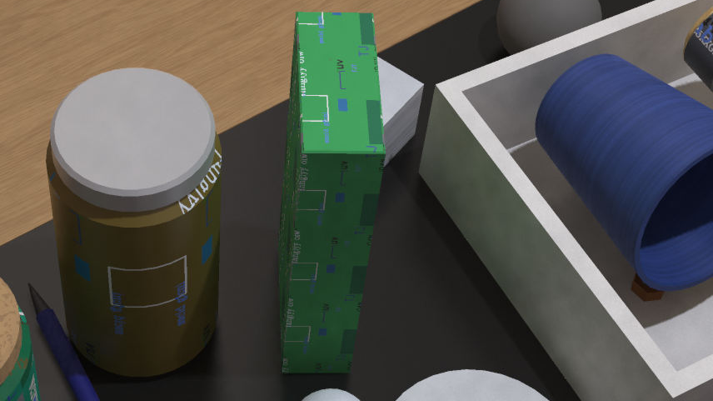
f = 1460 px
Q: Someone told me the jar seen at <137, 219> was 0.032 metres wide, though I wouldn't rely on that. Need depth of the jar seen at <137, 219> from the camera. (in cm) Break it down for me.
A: Actual size: about 7.4 cm
Opposite edges: (53, 222), (219, 222)
Size in the image = 219 - 53 = 166 px
Depth = focal length * actual size / size in the image = 1460 * 7.4 / 166 = 65.1 cm
